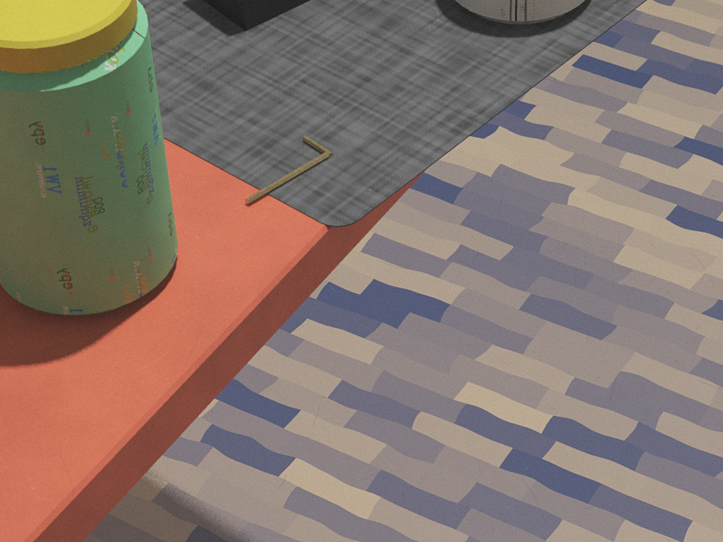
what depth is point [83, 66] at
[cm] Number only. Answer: 77.5
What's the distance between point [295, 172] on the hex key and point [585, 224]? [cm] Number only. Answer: 119.3
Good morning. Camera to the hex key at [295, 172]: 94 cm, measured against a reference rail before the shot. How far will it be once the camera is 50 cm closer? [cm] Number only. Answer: 44
